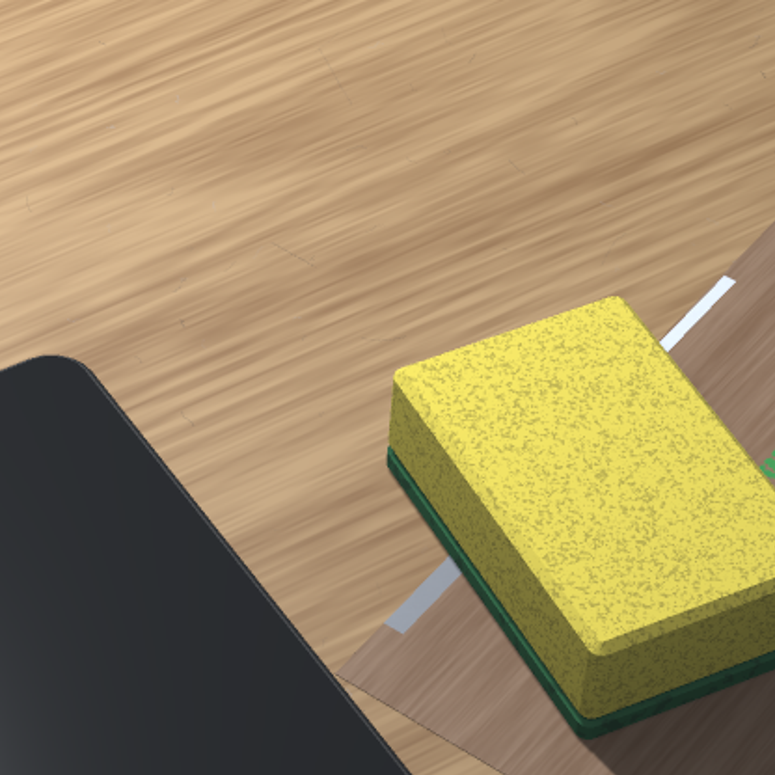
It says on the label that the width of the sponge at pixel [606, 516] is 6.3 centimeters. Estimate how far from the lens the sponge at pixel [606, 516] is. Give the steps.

True size ≈ 6.3 cm (as stated)
Opposite edges: (482, 597), (726, 426)
Size in the image = √((726 - 482)² + (597 - 426)²) = 298 px
Focal length ≈ 3440 px
Depth = focal length · true size / size in the image = 3440 · 6.3 / 298 = 72.7 cm
